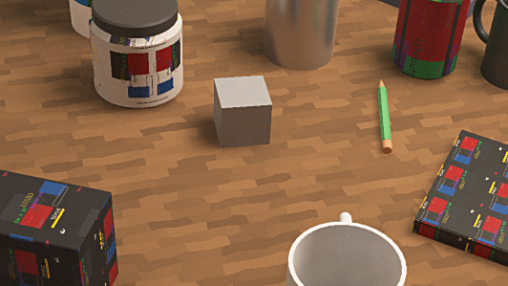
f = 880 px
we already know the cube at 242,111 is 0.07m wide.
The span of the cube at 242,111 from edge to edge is 0.07m.
